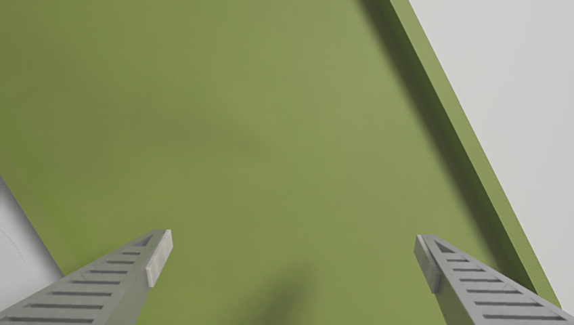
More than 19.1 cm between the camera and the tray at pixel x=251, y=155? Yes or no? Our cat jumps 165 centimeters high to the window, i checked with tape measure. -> No.
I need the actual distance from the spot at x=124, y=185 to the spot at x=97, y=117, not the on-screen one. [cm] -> 2.9 cm.
